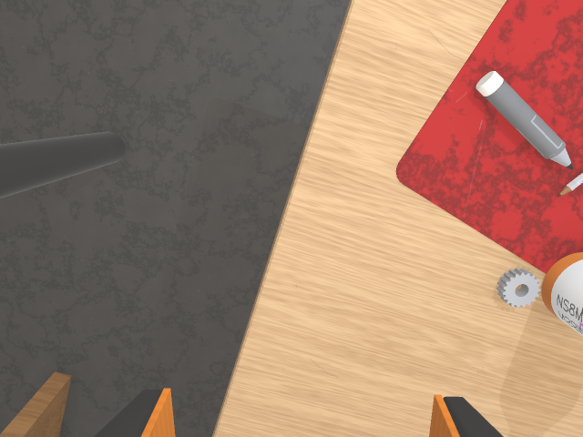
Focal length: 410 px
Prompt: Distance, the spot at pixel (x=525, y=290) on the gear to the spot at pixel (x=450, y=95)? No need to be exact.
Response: Looks like 20 centimeters.

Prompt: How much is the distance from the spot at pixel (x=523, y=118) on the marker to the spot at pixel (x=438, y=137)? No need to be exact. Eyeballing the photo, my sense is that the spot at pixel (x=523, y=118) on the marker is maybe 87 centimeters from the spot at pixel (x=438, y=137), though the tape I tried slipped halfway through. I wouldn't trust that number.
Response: Just about 7 centimeters.

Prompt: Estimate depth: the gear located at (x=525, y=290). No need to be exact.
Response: About 40 centimeters from the camera.

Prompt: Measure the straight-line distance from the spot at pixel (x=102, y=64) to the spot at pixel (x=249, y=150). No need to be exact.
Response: About 46 centimeters apart.

